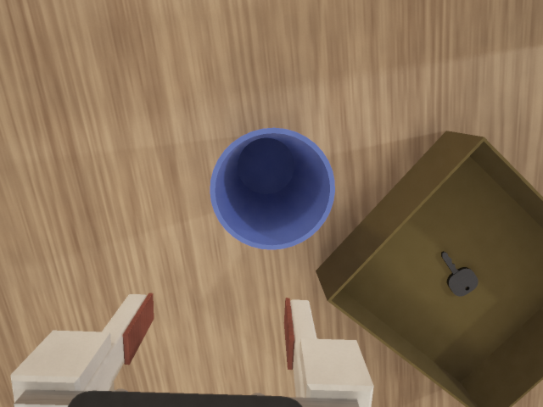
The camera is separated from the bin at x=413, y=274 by 34 centimetres.
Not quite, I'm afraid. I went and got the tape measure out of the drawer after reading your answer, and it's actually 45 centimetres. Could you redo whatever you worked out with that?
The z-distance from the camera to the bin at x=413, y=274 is 45 centimetres.
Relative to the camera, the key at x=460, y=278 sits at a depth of 45 centimetres.
